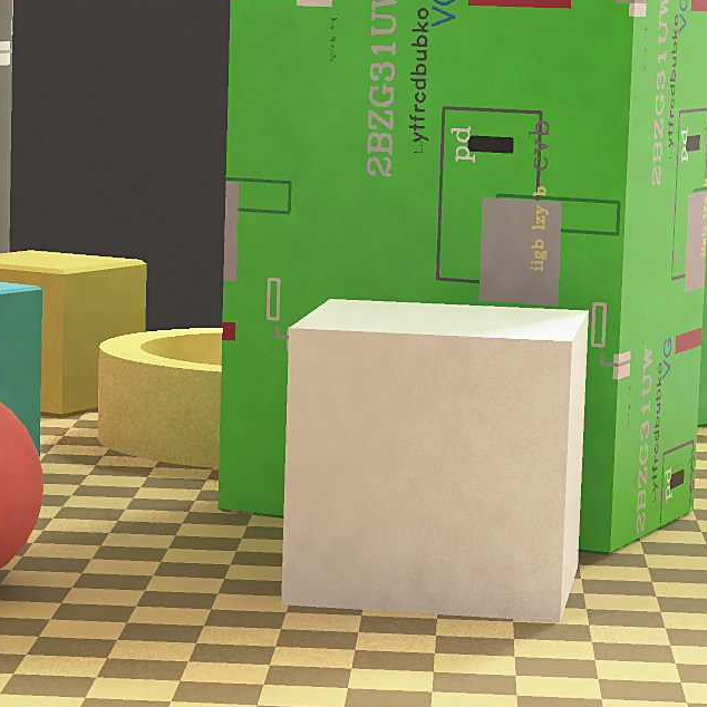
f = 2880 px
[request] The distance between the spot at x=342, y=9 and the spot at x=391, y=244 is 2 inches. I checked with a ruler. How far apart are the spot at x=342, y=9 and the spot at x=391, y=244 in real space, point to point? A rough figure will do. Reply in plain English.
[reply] I get 2 inches.
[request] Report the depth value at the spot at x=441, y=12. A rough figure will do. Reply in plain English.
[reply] That's 24 inches.
